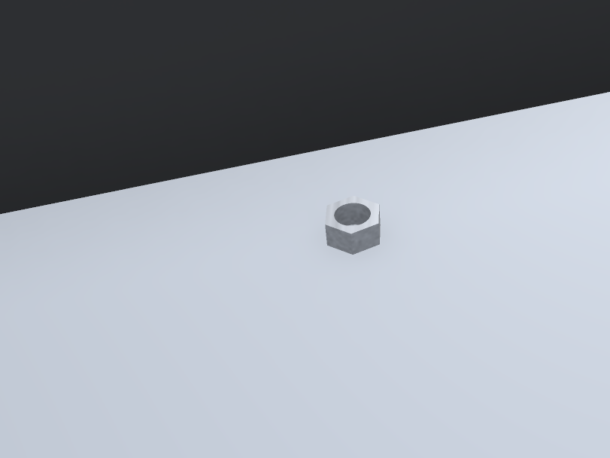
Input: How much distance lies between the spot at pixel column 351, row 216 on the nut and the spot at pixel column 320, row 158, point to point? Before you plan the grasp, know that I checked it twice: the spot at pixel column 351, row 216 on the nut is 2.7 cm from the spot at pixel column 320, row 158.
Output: 2.7 cm
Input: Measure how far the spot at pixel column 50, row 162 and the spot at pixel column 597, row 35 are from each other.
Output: 13.2 cm
